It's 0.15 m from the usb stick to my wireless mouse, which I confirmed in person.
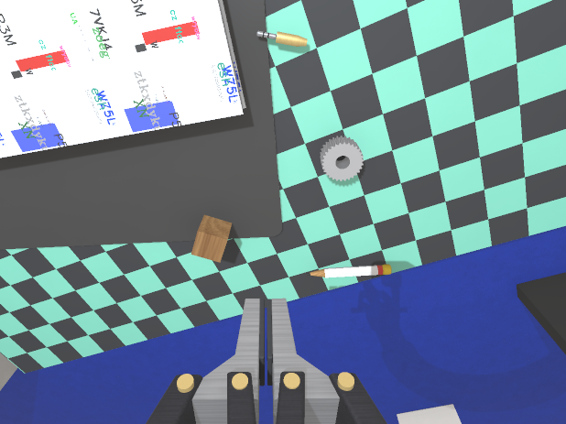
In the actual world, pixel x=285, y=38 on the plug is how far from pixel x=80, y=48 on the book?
Around 0.142 m, point to point.
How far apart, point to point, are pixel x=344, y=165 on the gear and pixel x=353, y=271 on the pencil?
Approximately 0.118 m.
